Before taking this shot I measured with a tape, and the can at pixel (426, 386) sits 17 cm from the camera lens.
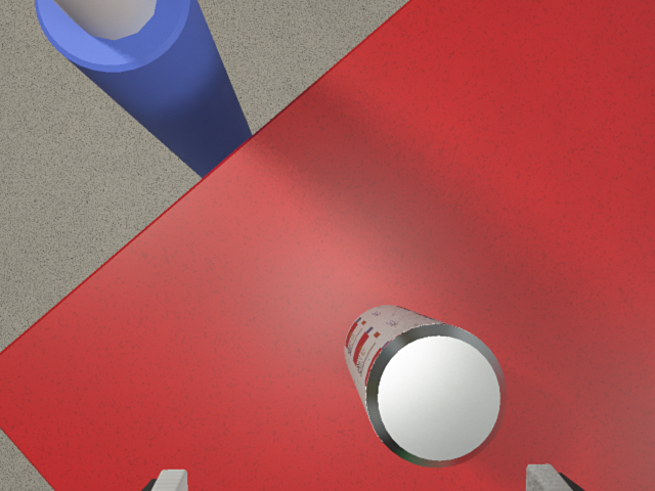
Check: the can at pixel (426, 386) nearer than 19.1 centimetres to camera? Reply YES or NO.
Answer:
YES
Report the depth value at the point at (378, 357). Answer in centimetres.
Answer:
17.3 centimetres
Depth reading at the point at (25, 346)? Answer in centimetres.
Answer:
27.6 centimetres
